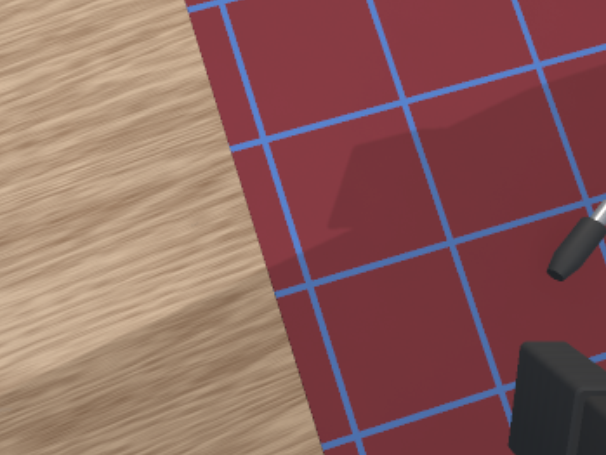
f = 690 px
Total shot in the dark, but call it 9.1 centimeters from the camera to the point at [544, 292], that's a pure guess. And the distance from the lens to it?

25.7 centimeters, roughly.

